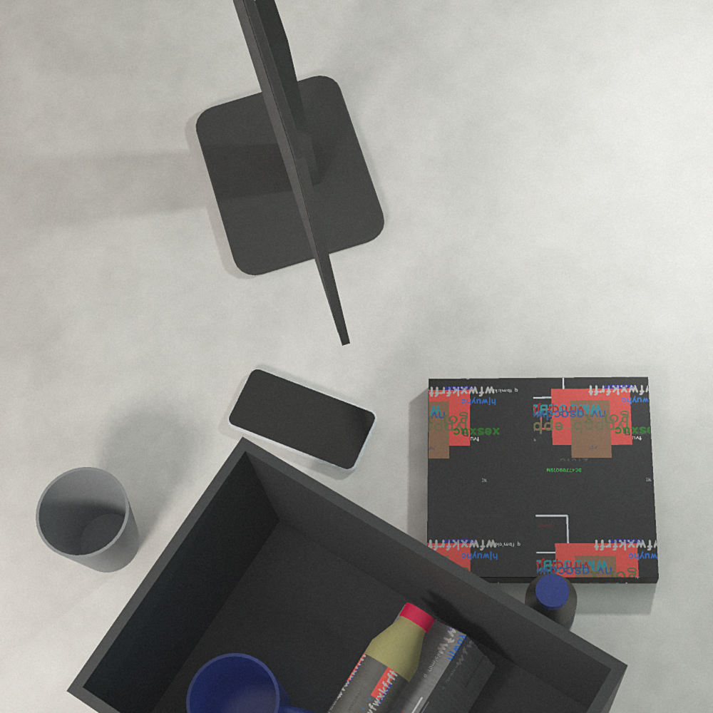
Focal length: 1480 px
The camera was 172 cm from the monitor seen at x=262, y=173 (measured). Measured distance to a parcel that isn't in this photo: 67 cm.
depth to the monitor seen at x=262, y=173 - 172 cm
